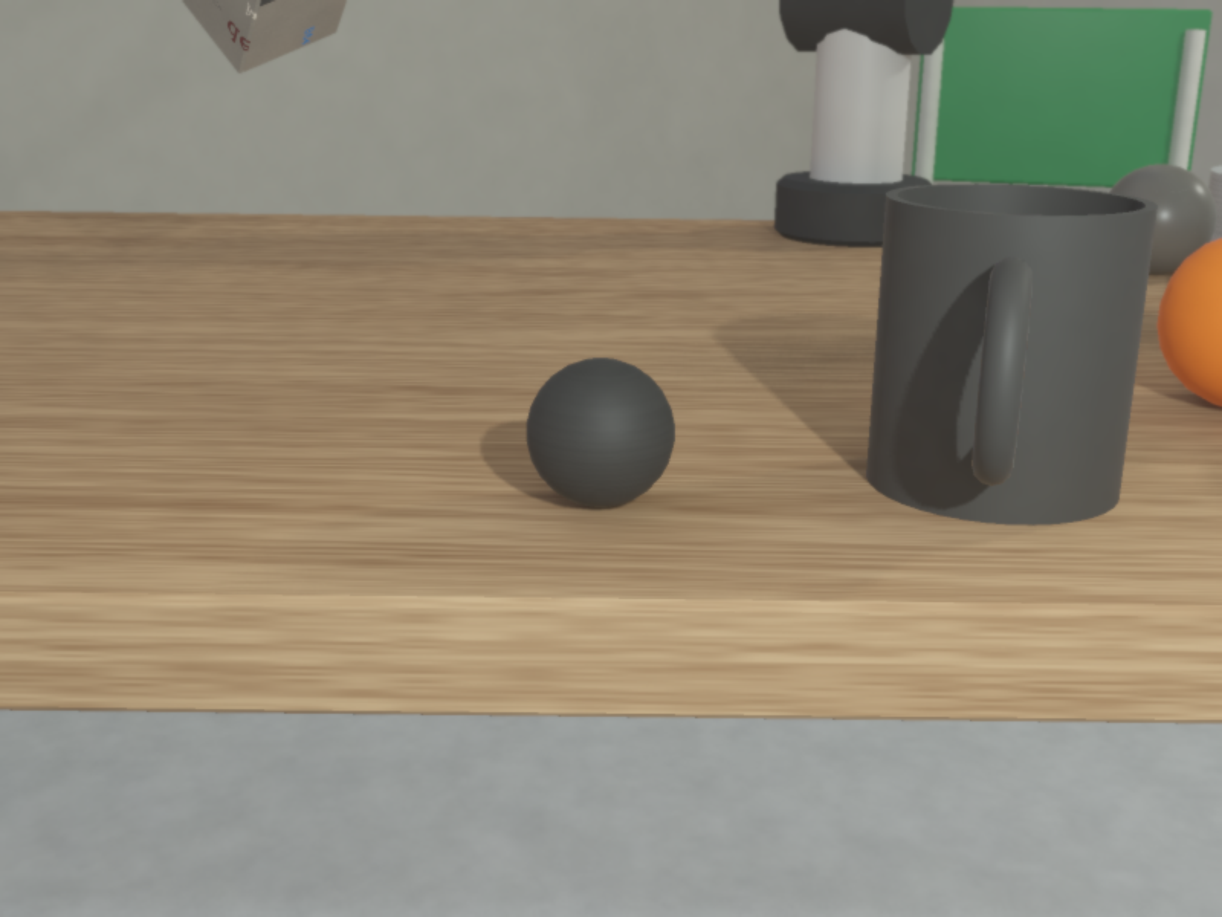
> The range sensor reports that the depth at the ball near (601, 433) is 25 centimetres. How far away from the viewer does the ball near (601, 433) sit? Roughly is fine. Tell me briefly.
It's 25 centimetres.
